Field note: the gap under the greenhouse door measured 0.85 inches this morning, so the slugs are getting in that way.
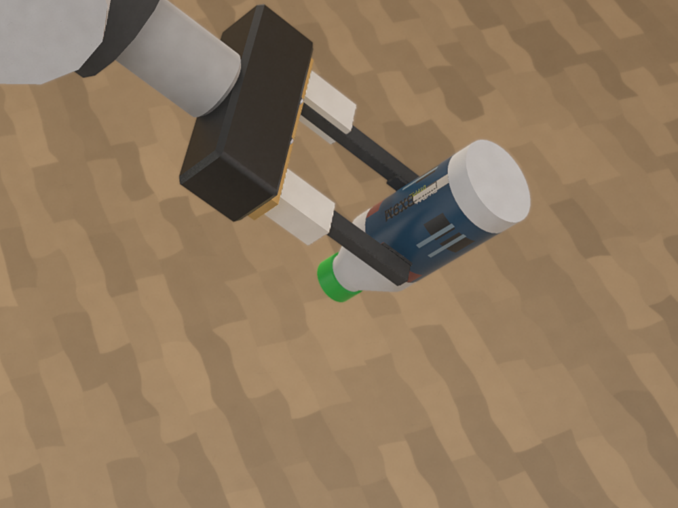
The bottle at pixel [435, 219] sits 40 inches from the camera.
